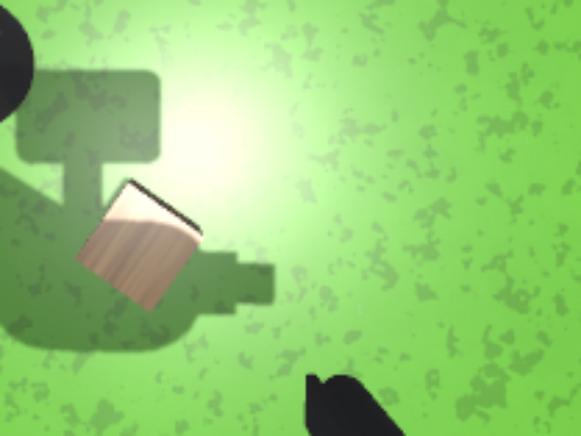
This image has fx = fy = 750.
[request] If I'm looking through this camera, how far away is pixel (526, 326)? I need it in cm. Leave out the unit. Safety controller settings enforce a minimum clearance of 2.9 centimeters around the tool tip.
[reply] 32.9
